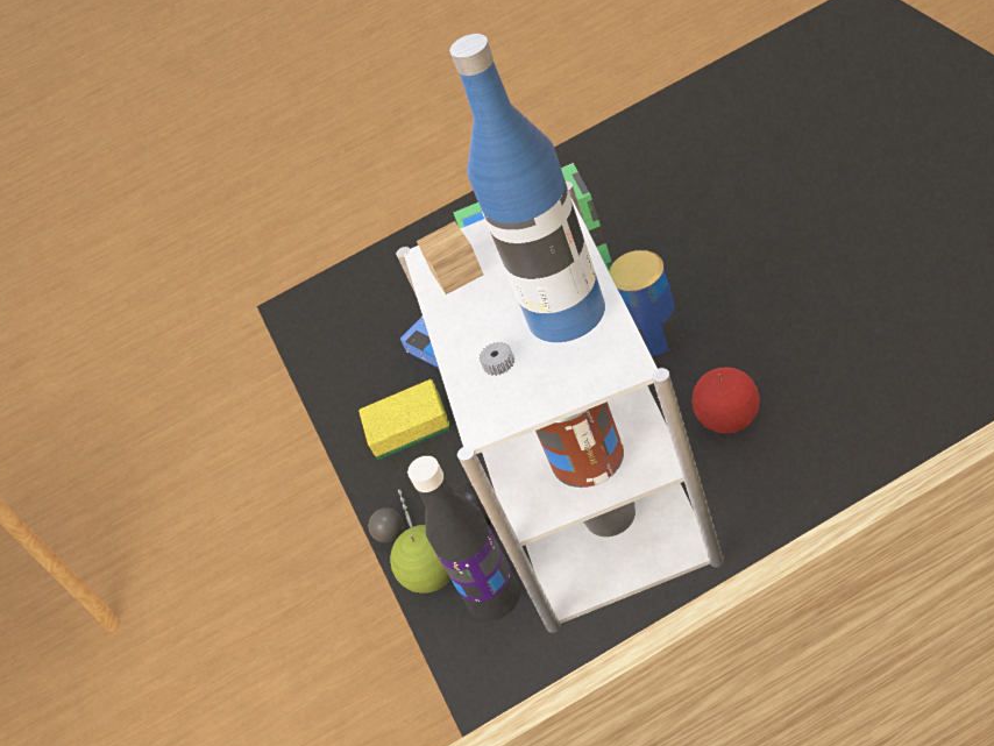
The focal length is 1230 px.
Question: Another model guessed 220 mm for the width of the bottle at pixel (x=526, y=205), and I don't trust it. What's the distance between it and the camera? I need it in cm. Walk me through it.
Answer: Physical size: about 7.4 cm
Edges: (478, 201), (562, 173)
Apparent size = sqrt((562 - 478)^2 + (201 - 173)^2) = 89 px
Distance from the camera = focal length * physical size / apparent size = 1230 * 7.4 / 89 = 102.3 cm
